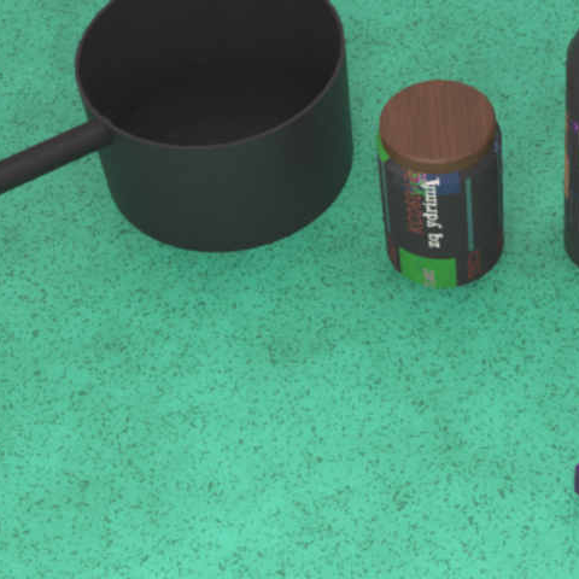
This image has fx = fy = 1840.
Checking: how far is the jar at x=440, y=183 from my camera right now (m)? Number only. 1.25
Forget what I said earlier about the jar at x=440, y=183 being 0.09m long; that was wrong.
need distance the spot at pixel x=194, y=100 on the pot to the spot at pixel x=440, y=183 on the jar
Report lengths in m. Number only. 0.31
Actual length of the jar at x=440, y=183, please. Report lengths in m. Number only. 0.15
